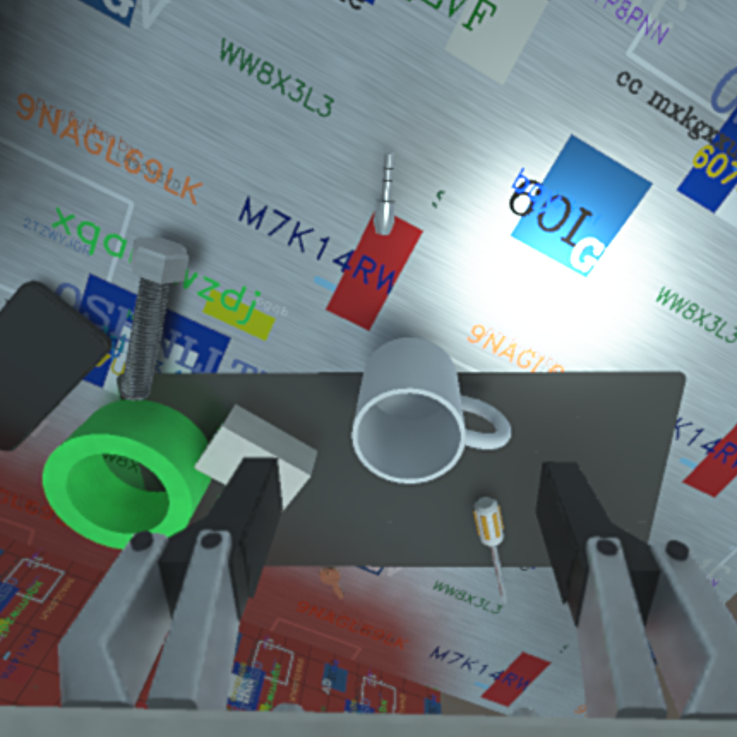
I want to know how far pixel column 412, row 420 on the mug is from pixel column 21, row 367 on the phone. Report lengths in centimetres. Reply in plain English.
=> Just about 29.6cm.
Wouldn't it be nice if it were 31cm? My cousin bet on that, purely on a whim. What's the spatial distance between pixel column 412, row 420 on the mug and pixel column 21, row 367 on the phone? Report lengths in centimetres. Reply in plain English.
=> I'd say 29.6cm.
